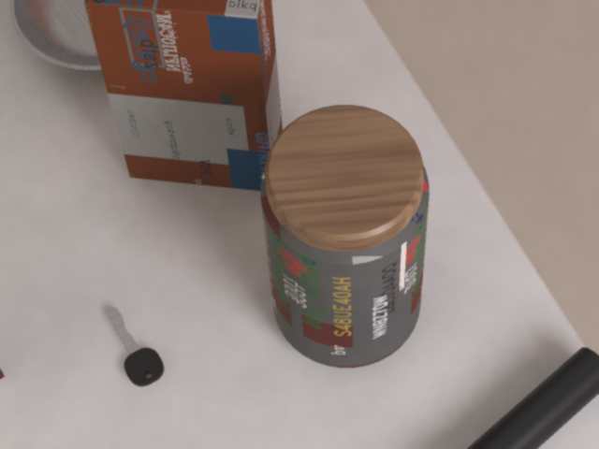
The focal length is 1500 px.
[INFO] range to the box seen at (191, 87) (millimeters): 798
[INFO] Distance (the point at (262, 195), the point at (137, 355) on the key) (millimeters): 150
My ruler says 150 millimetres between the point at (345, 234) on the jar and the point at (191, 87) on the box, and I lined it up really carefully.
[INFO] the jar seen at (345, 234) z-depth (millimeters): 712
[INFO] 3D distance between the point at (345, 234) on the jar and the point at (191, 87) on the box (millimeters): 150
